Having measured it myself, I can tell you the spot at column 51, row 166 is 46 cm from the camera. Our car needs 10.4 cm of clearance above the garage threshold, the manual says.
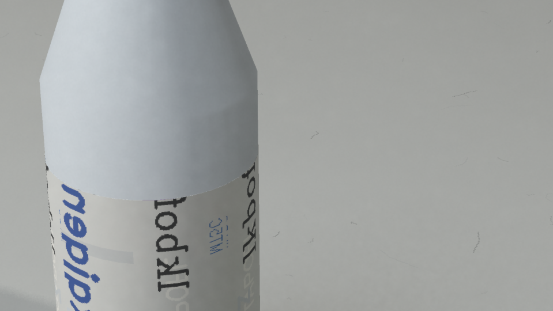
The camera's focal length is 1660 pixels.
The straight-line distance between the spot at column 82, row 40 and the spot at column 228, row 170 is 5.4 cm.
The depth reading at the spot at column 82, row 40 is 43.8 cm.
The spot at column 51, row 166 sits 46 cm from the camera.
